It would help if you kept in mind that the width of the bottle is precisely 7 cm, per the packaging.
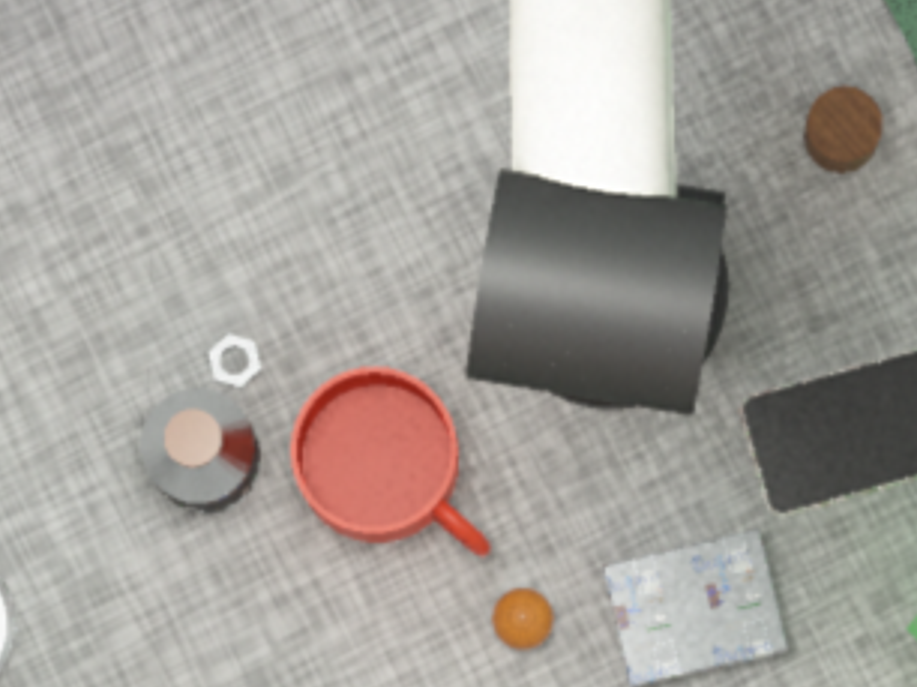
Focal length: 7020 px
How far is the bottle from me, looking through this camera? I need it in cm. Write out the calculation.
True span ~ 7.0 cm (from the question)
Edge pixels: (157, 406), (244, 493)
Span in the image = sqrt((244 - 157)**2 + (493 - 406)**2) = 123 px
Distance from the camera = focal length * true span / span in the image = 7020 * 7.0 / 123 = 399.5 cm
